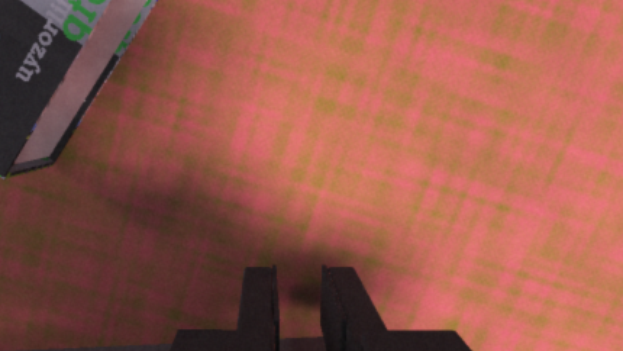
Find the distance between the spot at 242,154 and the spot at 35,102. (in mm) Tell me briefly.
It's about 55 mm.
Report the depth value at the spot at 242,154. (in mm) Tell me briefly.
The camera is 105 mm from the spot at 242,154.
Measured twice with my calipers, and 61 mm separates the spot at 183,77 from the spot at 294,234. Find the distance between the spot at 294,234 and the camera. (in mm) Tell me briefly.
That's 117 mm.
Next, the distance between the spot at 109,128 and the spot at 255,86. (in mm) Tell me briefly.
48 mm
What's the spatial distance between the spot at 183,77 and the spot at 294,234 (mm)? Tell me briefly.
That's given as 61 mm.
